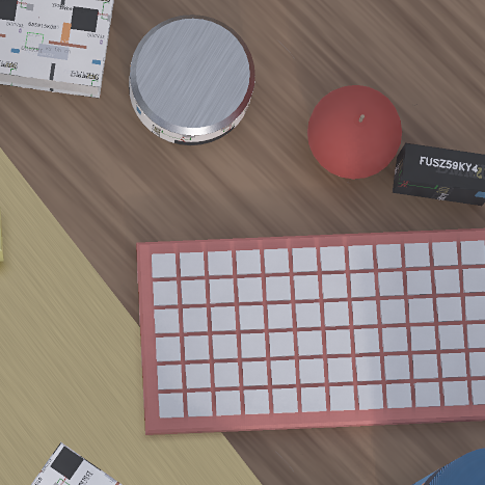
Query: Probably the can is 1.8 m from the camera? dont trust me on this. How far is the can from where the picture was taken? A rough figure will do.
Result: Approximately 1.4 m.
